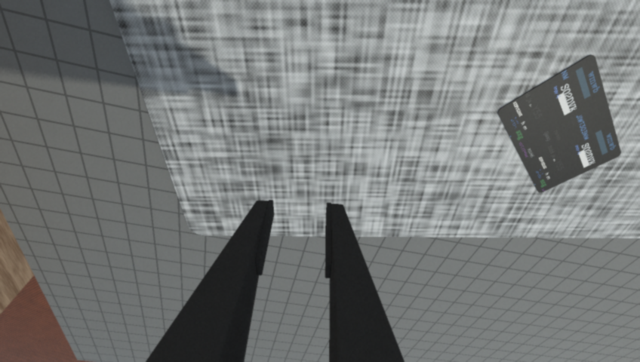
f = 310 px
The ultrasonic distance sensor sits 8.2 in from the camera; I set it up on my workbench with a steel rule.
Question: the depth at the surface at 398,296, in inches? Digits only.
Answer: 12.4

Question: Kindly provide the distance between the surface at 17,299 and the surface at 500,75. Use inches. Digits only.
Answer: 87.1

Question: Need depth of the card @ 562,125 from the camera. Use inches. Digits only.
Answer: 7.7

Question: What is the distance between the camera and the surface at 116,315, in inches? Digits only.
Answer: 13.3

